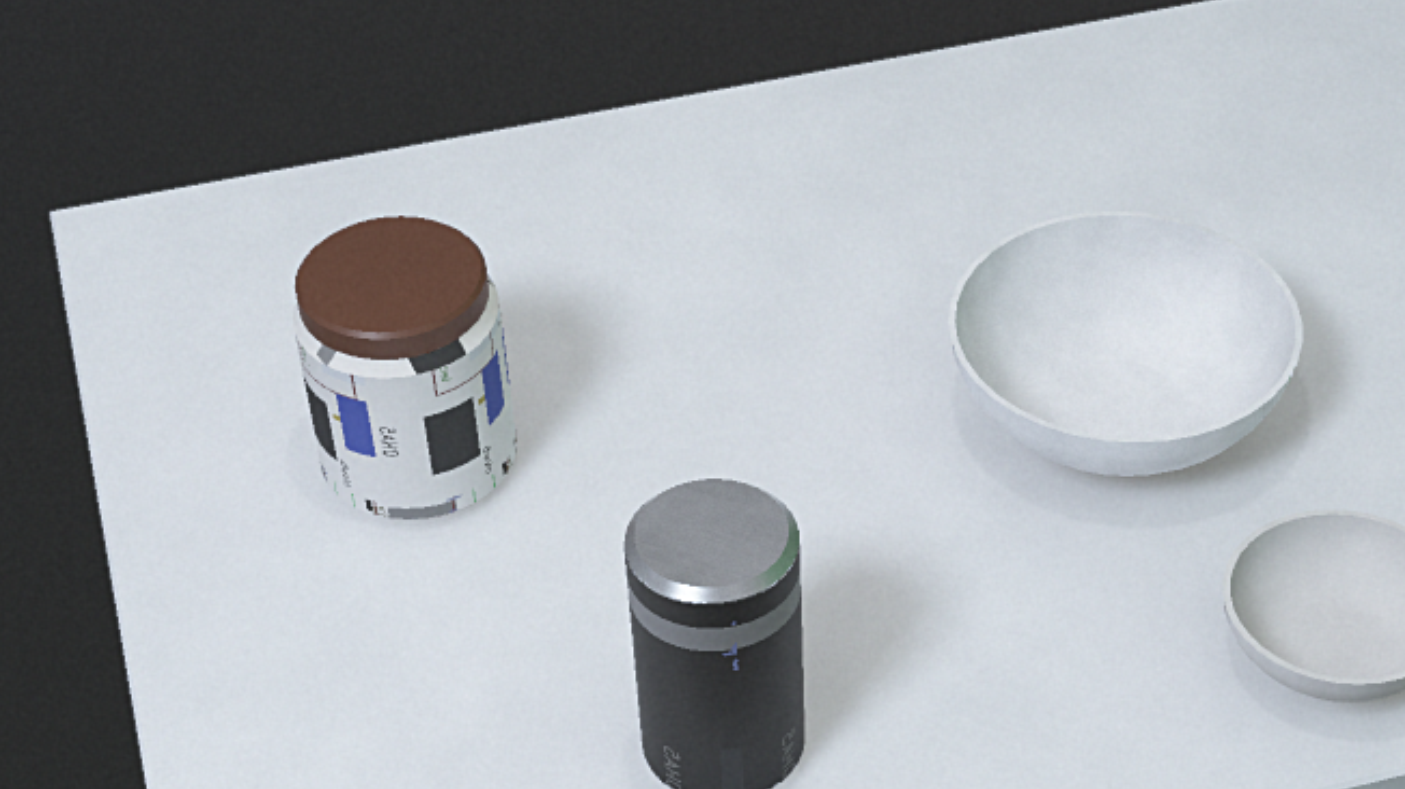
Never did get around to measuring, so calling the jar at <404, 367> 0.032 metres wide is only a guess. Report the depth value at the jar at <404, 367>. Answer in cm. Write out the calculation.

Physical size: about 8.3 cm
Endpoints: (307, 386), (502, 348)
Apparent size = sqrt((502 - 307)^2 + (386 - 348)^2) = 199 px
Focal length: about 2800 px
Depth = focal length * physical size / apparent size = 2800 * 8.3 / 199 = 116.8 cm
